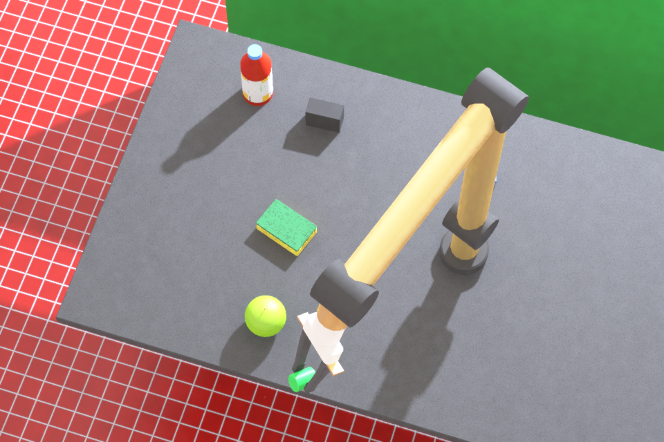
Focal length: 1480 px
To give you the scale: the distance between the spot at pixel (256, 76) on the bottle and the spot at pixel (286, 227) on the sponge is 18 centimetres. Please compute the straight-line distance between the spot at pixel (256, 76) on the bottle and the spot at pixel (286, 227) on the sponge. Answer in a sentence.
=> Measured point to point, the spot at pixel (256, 76) on the bottle and the spot at pixel (286, 227) on the sponge are 18 centimetres apart.
